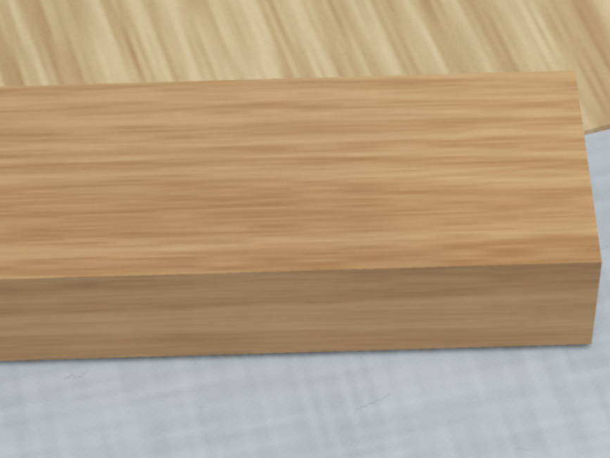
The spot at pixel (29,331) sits 19.7 in from the camera.
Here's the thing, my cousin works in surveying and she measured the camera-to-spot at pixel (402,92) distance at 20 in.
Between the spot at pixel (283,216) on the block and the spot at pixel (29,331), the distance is 2 in.
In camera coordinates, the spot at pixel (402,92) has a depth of 20 in.
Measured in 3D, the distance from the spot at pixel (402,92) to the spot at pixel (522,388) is 2.4 in.
